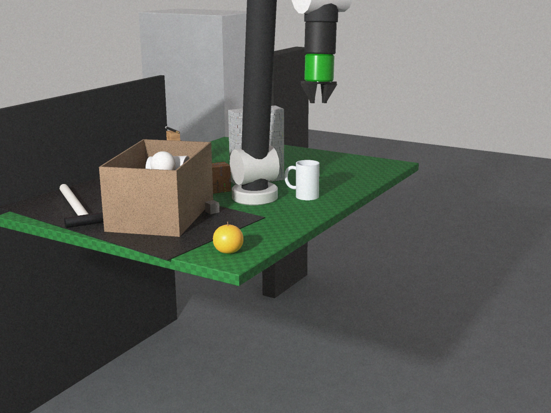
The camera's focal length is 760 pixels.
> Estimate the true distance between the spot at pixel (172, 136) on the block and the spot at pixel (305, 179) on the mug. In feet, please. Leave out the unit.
1.5
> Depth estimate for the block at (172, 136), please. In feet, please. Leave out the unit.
7.6
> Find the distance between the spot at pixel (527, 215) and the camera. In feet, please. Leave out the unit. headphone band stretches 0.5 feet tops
15.2
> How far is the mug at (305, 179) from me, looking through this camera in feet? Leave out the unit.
7.1
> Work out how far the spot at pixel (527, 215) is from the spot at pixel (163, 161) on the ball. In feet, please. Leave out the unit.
10.6
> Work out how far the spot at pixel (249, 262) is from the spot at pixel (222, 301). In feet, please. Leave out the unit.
6
